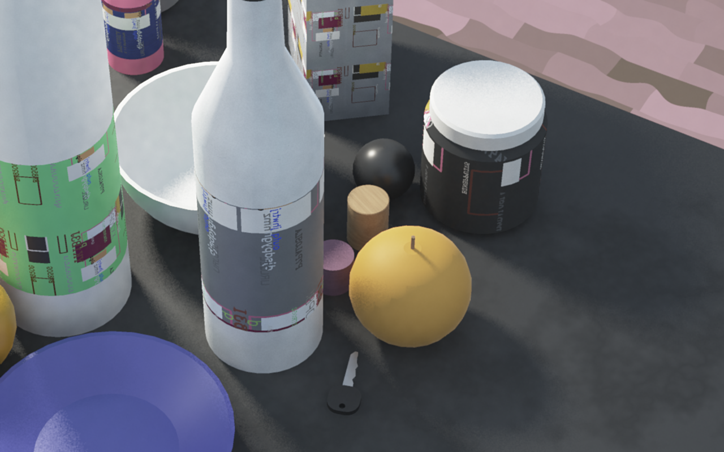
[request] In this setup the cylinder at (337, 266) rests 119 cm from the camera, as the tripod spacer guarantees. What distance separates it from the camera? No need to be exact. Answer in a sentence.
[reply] The cylinder at (337, 266) is at a depth of 119 cm.
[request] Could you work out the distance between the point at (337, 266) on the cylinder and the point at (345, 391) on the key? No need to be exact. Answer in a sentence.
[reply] In the real scene, the point at (337, 266) on the cylinder and the point at (345, 391) on the key are separated by 9 cm, point to point.
